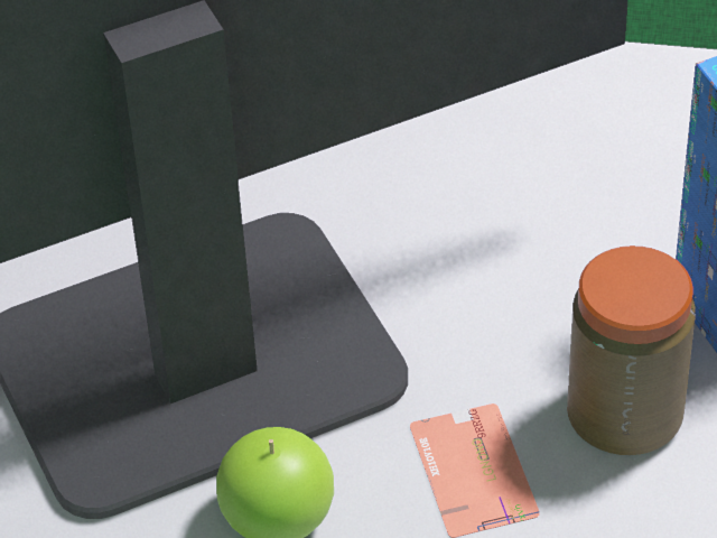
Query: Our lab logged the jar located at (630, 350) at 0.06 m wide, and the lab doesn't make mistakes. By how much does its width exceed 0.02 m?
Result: 0.04 m
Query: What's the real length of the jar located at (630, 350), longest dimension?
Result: 0.11 m
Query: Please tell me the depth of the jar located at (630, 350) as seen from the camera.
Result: 1.15 m
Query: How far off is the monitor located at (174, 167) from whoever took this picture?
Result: 1.11 m
